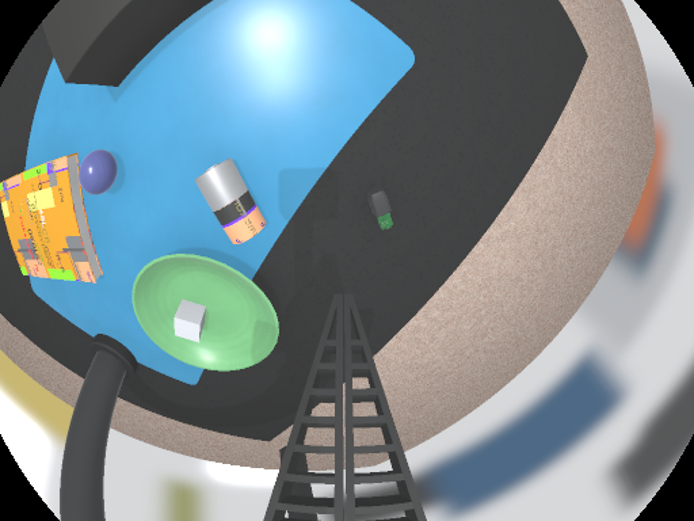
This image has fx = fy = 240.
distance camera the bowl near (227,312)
approximately 9.4 inches

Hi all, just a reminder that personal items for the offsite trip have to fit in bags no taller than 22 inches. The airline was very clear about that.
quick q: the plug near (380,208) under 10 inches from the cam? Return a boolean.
true

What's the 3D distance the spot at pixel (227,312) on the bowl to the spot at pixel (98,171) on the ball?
approximately 7.6 inches

